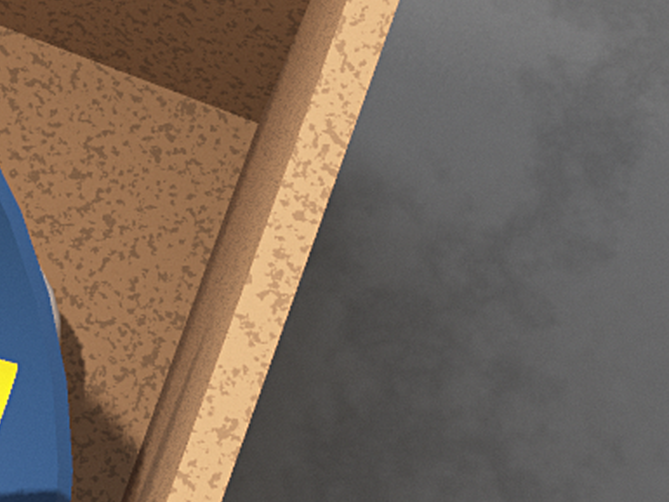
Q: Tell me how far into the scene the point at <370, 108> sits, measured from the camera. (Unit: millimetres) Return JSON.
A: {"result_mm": 1364}
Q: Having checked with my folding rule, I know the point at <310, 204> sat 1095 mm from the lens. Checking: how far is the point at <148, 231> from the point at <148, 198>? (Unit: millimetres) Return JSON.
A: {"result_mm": 7}
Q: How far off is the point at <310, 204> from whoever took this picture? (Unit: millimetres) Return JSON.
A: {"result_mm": 1095}
